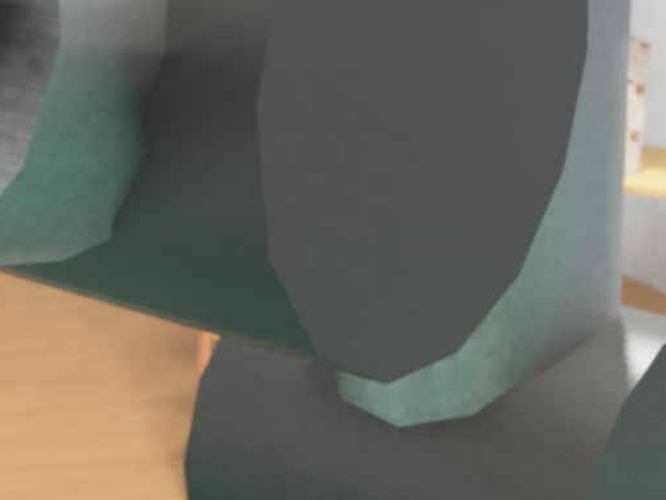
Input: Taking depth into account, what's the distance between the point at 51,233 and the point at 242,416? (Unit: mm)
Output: 183 mm
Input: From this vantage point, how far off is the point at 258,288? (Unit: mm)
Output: 235 mm
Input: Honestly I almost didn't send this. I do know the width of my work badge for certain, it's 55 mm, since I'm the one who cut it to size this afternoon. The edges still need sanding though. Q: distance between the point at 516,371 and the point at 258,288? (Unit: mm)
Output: 156 mm
